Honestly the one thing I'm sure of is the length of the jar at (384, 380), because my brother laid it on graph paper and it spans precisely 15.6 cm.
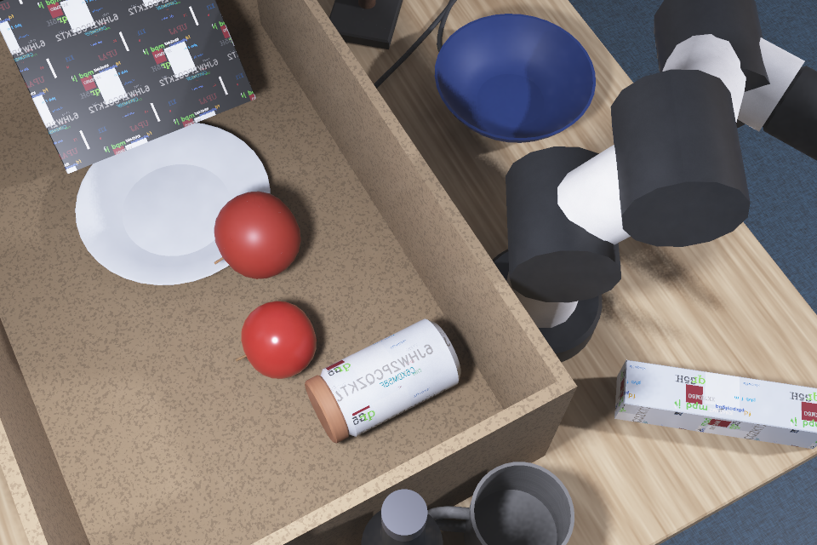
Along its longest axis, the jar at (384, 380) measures 15.6 cm.
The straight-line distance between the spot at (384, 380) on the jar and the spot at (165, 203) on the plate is 37.6 cm.
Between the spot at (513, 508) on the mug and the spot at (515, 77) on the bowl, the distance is 57 cm.
